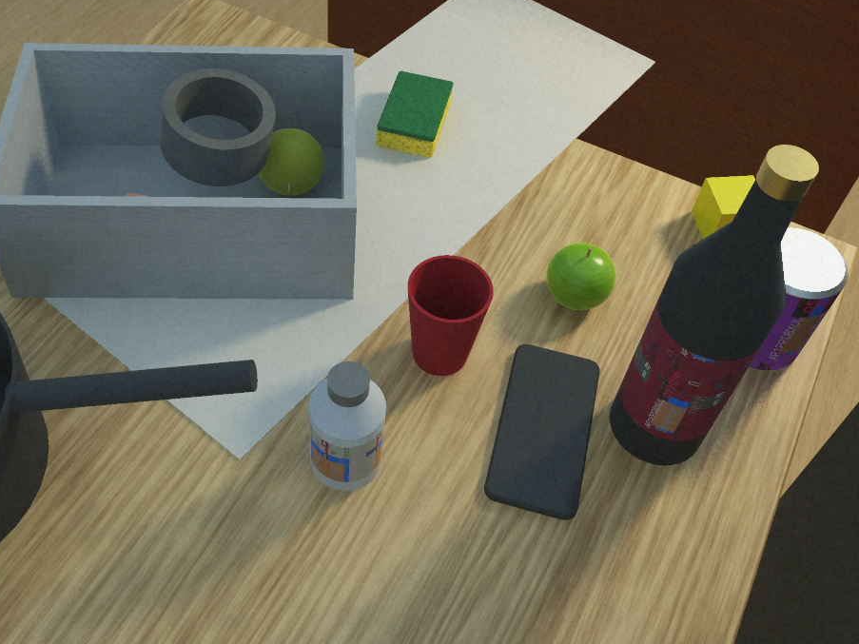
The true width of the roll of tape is 94 millimeters.
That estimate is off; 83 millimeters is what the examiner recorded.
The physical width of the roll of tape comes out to 83 millimeters.
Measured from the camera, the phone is 694 millimeters away.
